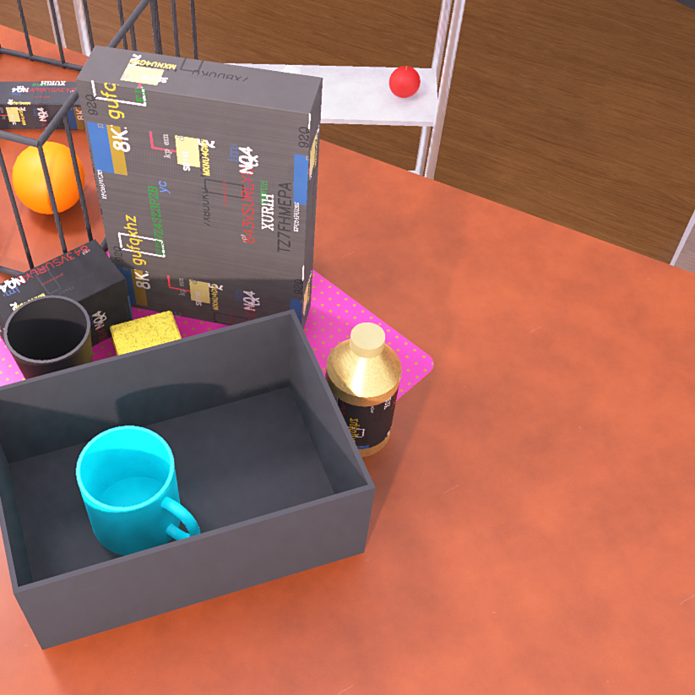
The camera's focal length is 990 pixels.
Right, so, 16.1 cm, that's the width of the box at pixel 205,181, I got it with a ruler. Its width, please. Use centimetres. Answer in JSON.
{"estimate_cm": 16.1}
